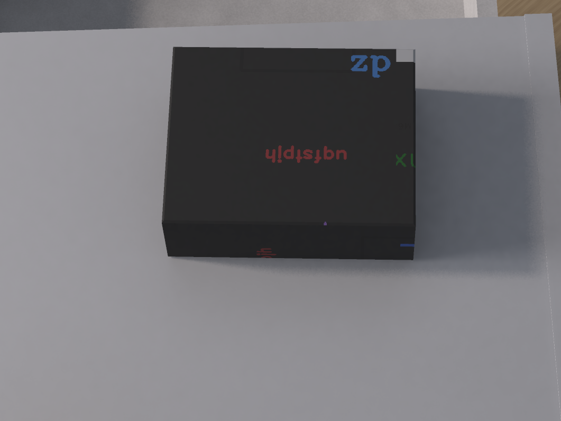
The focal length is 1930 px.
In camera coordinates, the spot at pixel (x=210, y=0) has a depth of 83.8 cm.
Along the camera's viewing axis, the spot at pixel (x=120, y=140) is 71.7 cm out.
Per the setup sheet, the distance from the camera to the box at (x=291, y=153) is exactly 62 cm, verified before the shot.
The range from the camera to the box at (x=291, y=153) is 62 cm.
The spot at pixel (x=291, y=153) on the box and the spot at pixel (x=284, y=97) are 2.1 cm apart.
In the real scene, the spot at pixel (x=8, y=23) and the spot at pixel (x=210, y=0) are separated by 8 cm, point to point.
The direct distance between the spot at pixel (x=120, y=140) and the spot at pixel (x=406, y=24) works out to 10.8 cm.
